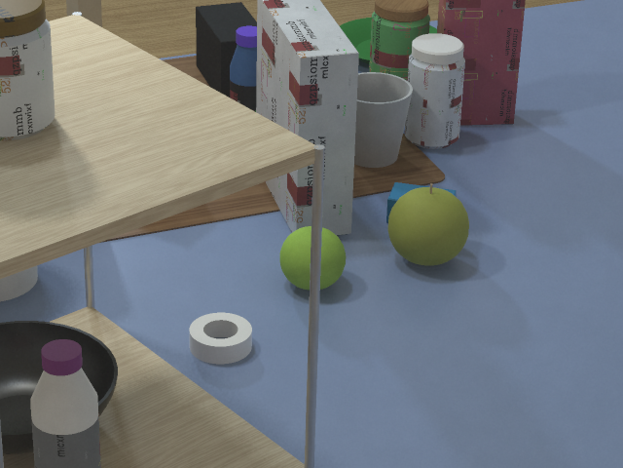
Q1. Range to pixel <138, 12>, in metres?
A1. 4.26

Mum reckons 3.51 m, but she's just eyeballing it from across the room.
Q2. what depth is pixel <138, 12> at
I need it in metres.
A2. 4.26

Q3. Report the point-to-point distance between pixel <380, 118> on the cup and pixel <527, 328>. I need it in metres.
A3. 0.35

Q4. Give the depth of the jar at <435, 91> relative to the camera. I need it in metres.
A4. 1.88

